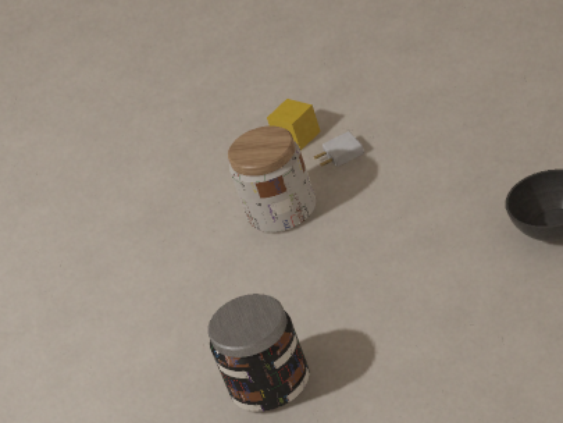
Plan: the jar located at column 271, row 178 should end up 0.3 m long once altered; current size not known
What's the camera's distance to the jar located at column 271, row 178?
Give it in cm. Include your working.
True span ≈ 12.6 cm
Opposite edges: (254, 128), (287, 229)
Span in the image = sqrt((287 - 254)^2 + (229 - 128)^2) = 106 px
Focal length ≈ 1470 px
Distance from the camera = focal length * true span / span in the image = 1470 * 12.6 / 106 = 174.7 cm
